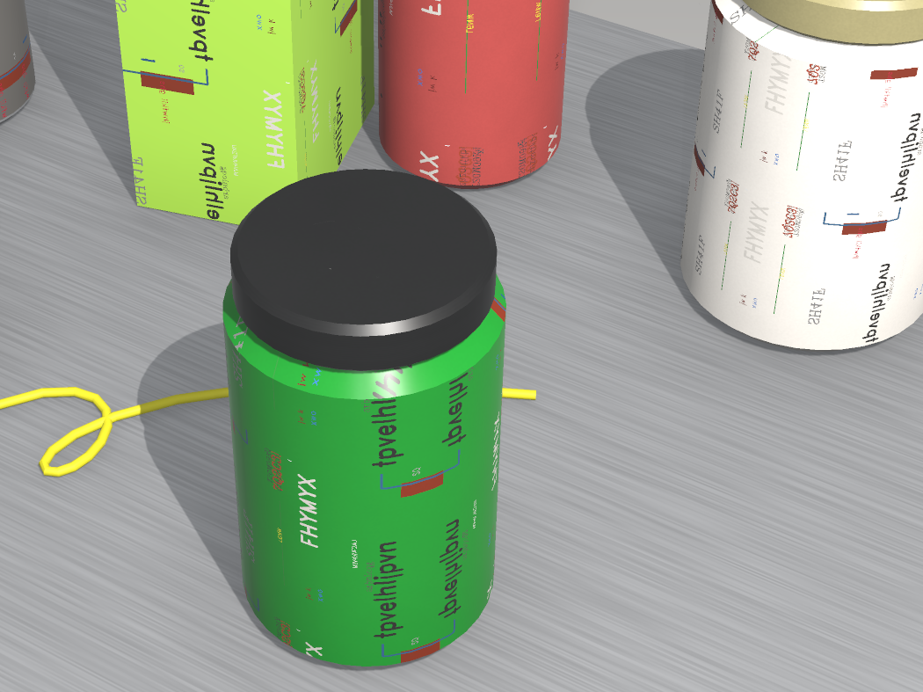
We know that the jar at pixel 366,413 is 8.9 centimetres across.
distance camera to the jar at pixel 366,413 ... 62.5 centimetres
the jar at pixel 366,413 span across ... 8.9 centimetres
